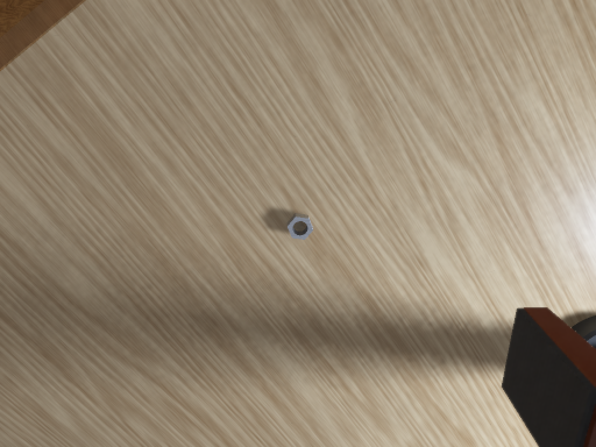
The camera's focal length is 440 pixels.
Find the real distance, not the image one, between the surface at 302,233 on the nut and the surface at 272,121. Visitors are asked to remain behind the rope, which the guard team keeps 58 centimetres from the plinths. 9.6 centimetres
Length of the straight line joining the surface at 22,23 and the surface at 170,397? 91.7 centimetres
